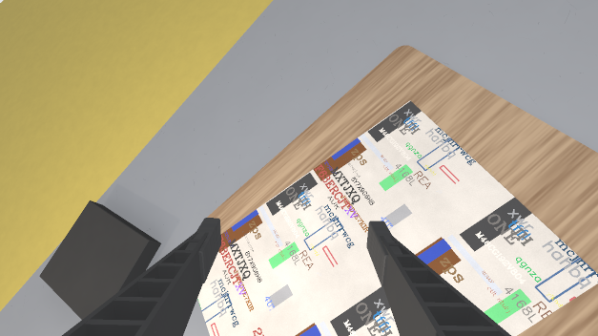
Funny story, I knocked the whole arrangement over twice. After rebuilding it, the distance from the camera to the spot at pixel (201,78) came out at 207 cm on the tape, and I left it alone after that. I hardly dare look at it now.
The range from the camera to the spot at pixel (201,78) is 207 cm.
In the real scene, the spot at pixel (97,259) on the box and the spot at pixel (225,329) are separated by 23 cm, point to point.
